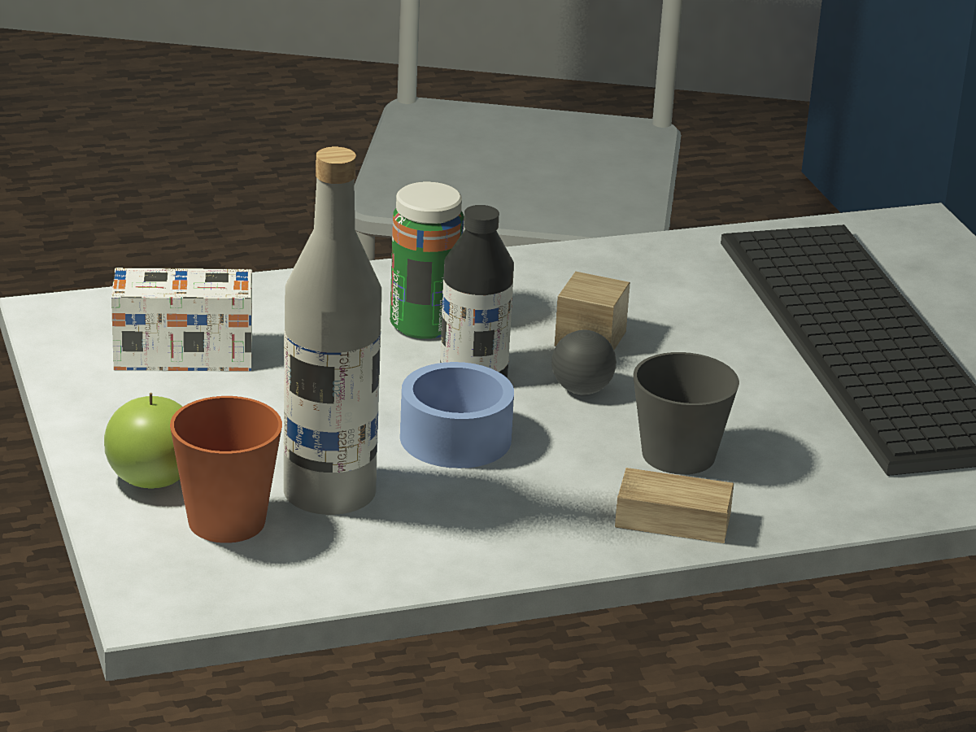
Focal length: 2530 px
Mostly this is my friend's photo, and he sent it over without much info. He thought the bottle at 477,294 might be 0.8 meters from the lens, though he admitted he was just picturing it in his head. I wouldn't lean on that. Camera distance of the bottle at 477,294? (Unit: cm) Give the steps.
True size ≈ 5.9 cm
Edges: (443, 288), (512, 292)
Apparent size = √((512 - 443)² + (292 - 288)²) = 69 px
Distance = focal length · true size / apparent size = 2530 · 5.9 / 69 = 216.3 cm
